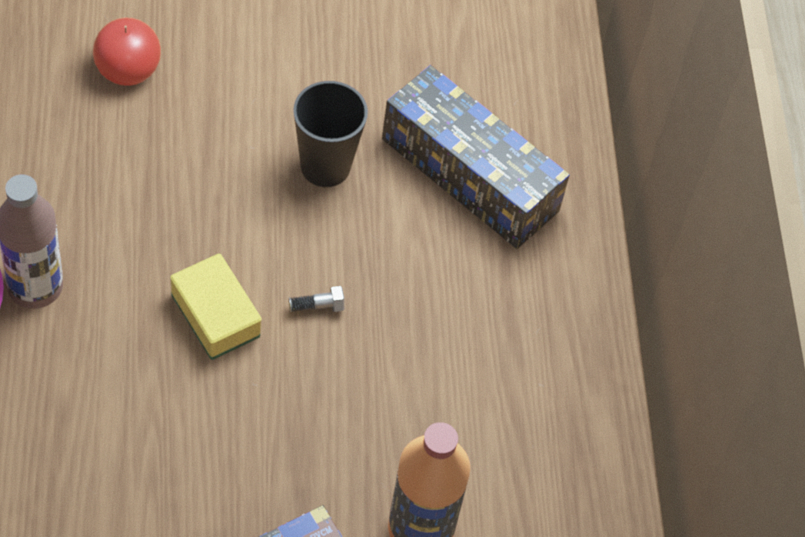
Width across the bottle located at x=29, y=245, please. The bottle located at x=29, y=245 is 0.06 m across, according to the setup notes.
0.06 m.

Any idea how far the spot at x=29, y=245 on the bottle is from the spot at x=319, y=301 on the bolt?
0.33 m.

